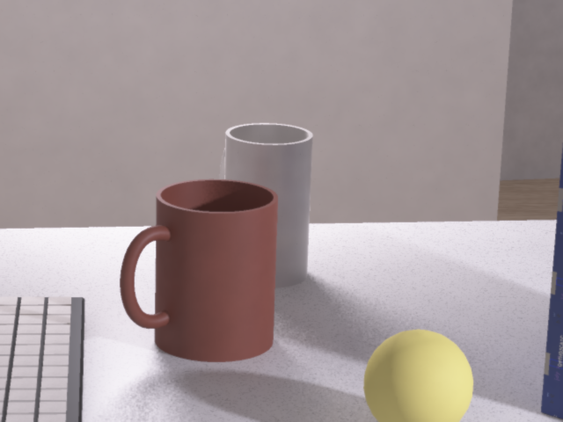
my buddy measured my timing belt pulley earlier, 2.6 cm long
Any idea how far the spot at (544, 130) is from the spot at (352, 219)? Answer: 142.2 cm
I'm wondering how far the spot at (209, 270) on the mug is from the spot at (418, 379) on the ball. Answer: 19 cm
